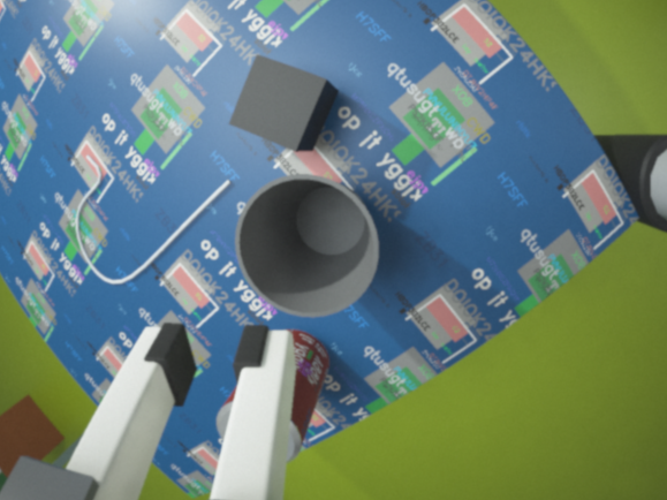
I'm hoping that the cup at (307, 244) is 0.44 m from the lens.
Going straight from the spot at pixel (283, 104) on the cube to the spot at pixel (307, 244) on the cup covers 0.125 m.
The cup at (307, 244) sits 0.331 m from the camera.
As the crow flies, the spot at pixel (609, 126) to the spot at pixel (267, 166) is 1.248 m.
